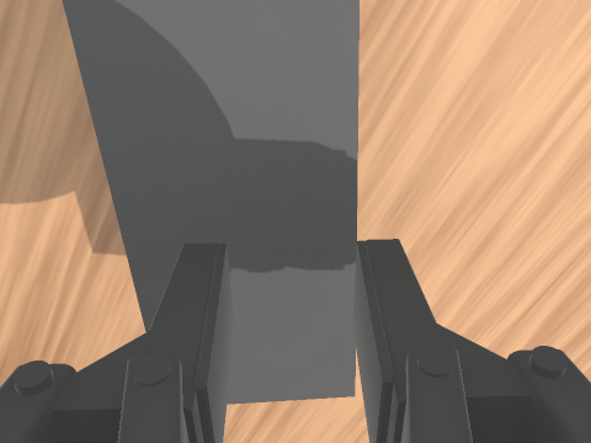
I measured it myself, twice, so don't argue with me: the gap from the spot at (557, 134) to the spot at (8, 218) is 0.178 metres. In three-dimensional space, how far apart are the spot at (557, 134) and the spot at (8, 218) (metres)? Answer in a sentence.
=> I get 0.178 metres.
